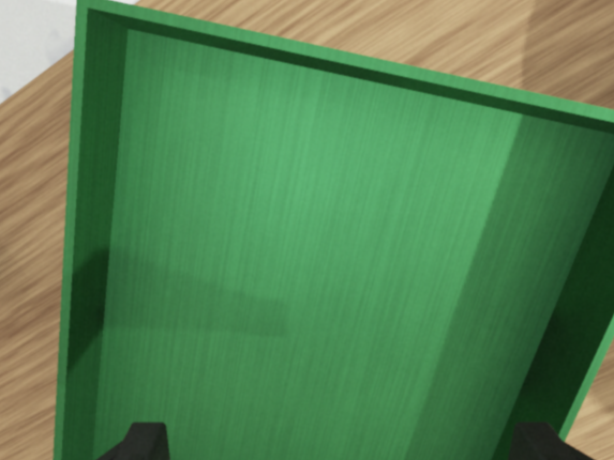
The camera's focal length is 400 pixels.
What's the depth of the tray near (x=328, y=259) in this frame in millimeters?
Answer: 132 millimetres
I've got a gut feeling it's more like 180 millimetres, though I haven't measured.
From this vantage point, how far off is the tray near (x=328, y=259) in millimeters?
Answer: 132 millimetres
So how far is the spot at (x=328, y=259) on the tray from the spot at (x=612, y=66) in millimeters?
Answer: 100 millimetres
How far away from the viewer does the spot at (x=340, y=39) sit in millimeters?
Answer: 118 millimetres
